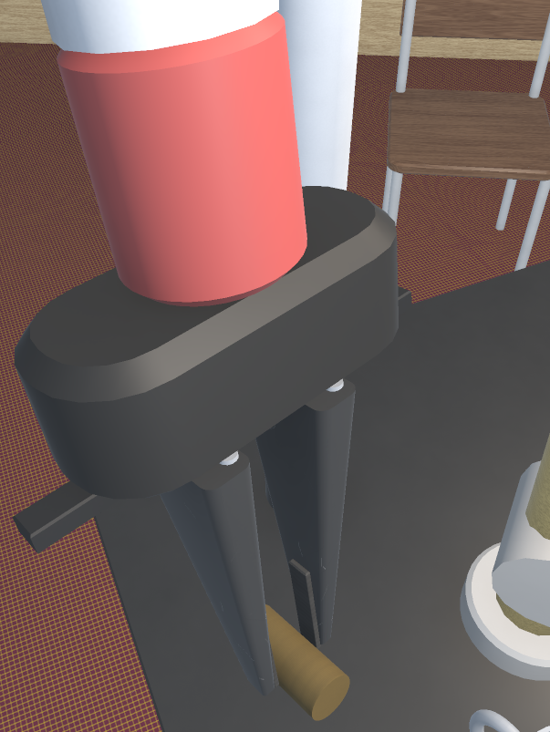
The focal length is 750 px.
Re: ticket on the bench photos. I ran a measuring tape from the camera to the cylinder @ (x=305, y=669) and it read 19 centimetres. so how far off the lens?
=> 19 centimetres
